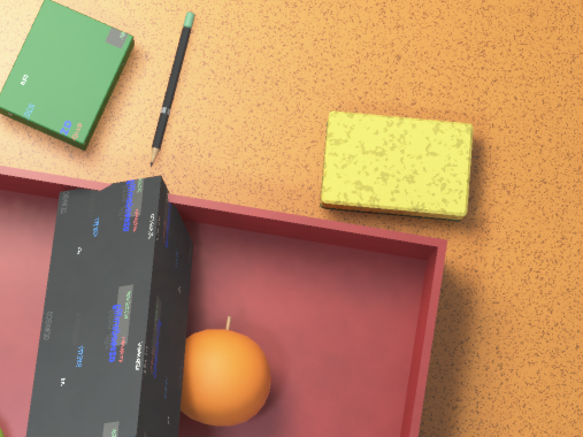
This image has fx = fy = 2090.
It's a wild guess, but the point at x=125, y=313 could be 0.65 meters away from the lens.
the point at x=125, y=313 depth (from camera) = 1.38 meters
